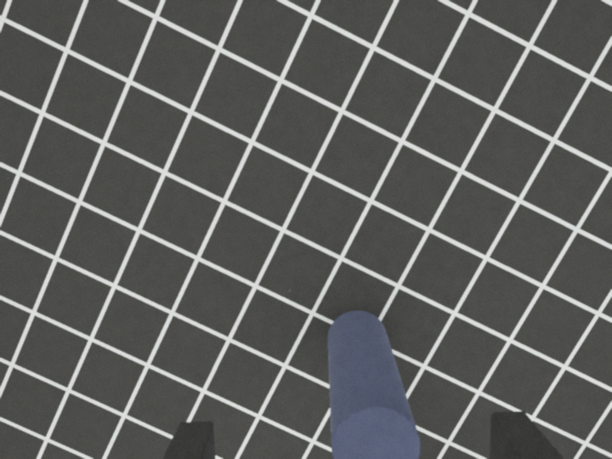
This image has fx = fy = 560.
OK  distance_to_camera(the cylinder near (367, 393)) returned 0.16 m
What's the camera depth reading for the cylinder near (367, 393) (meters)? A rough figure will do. 0.16 m
